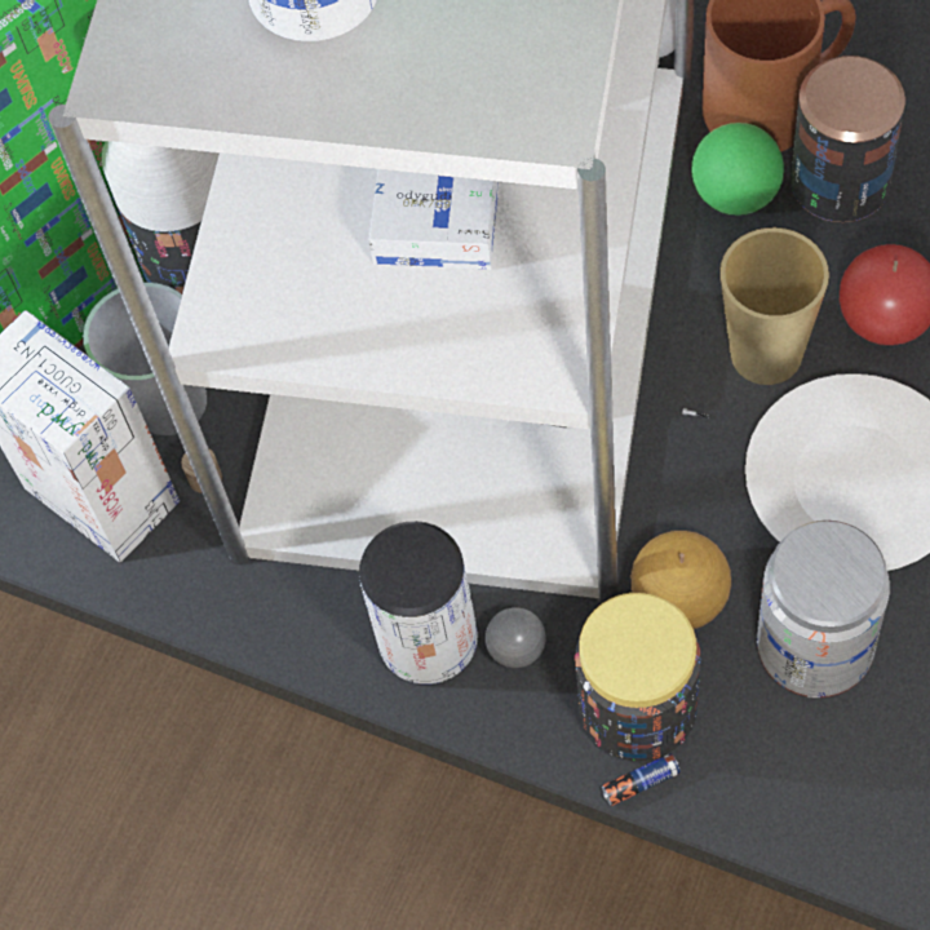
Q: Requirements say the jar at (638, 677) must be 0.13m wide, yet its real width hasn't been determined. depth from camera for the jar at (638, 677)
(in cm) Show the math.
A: Actual size ≈ 7.5 cm
Edge pixels: (578, 676), (698, 676)
Size in pixels = 698 - 578 = 120 px
Focal length ≈ 2160 px
Distance from the camera = focal length × actual size / size in pixels = 2160 × 7.5 / 120 = 135.0 cm
